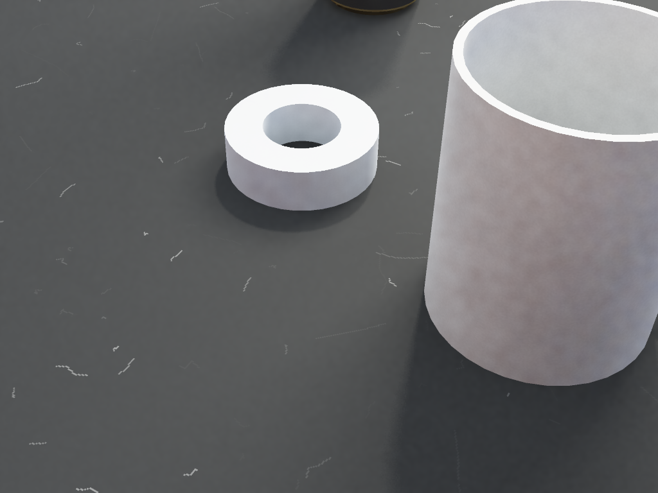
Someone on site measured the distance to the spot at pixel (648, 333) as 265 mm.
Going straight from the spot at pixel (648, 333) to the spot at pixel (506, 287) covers 55 mm.
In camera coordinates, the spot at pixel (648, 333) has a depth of 265 mm.
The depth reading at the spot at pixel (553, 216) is 219 mm.
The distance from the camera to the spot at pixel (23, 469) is 236 mm.
